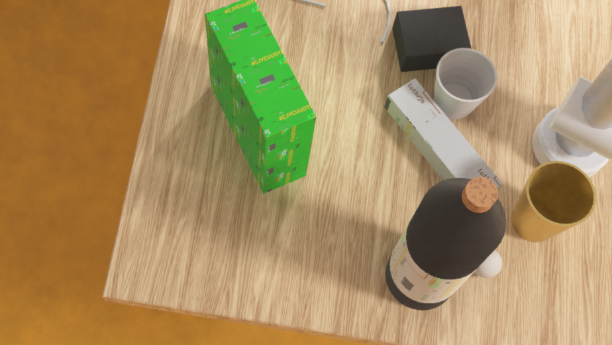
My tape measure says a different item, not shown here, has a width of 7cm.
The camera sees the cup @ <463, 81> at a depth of 120cm.
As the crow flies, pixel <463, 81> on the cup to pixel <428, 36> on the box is 8cm.
